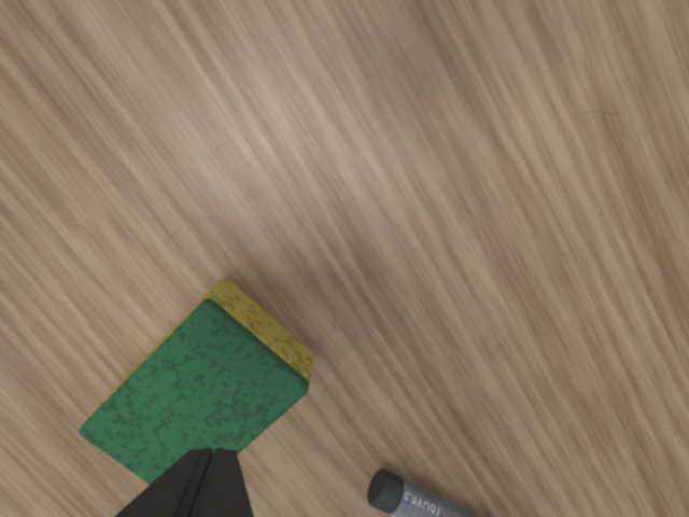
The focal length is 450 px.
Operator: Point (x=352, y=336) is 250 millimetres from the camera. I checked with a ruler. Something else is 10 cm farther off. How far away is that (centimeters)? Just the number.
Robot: 35
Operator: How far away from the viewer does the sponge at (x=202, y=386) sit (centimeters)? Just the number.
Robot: 22
